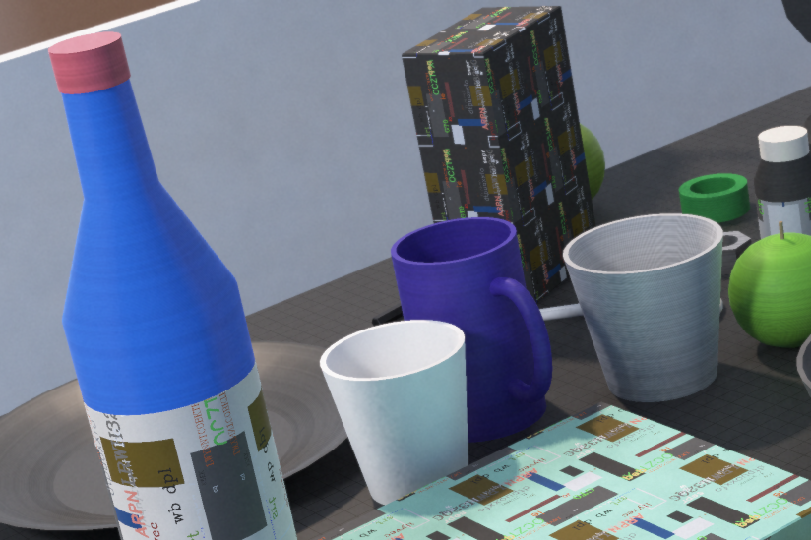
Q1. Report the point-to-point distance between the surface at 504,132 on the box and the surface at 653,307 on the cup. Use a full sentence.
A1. From the surface at 504,132 on the box to the surface at 653,307 on the cup it is 206 millimetres.

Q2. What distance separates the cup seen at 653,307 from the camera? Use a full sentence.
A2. Relative to the camera, the cup seen at 653,307 sits at a depth of 1151 millimetres.

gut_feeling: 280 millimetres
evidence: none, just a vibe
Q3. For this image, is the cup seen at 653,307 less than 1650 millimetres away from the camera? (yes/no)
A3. Yes.

